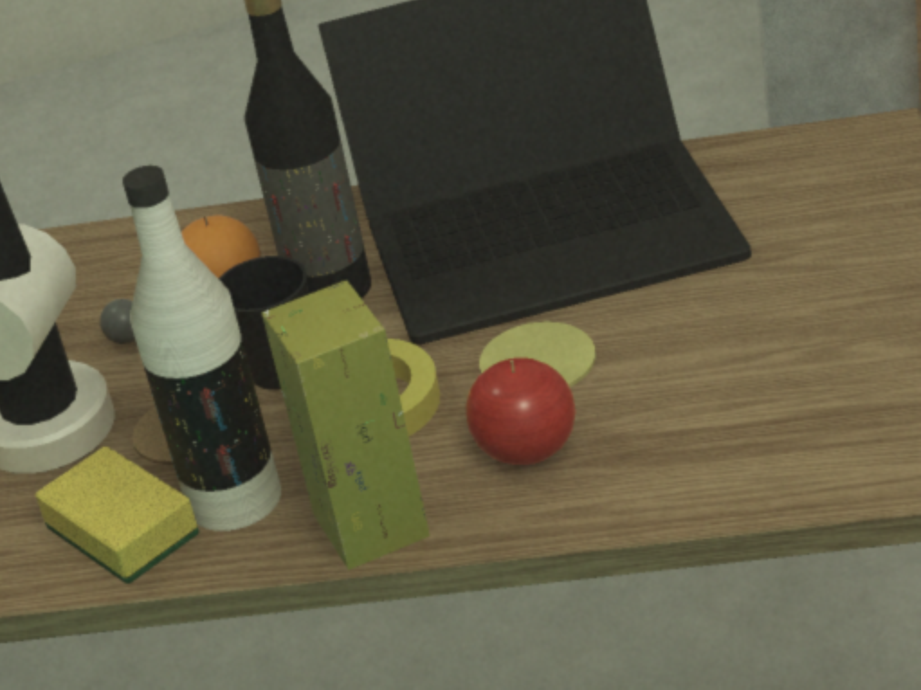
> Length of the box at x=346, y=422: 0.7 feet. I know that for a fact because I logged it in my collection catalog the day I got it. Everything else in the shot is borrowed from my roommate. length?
It's 0.7 feet long.
